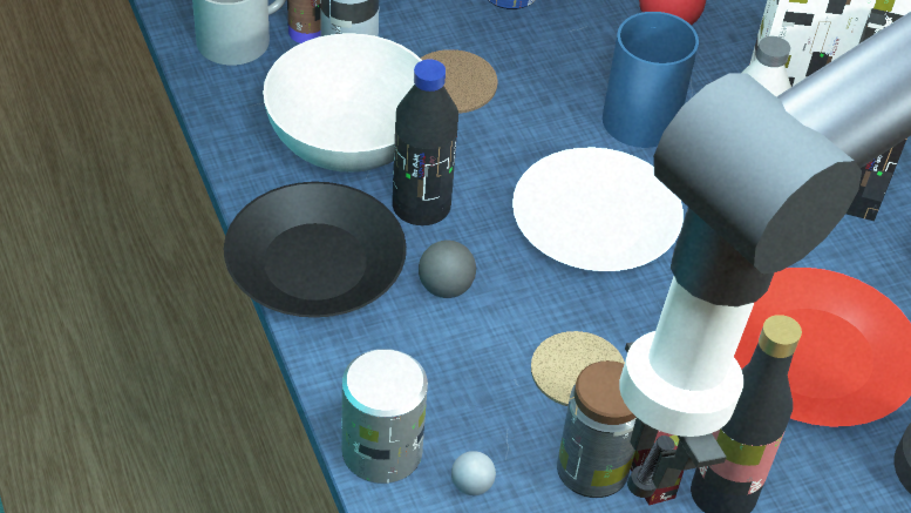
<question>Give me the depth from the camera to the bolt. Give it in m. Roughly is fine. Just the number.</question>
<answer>1</answer>
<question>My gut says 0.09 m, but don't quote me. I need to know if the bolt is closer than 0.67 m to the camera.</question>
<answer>No</answer>
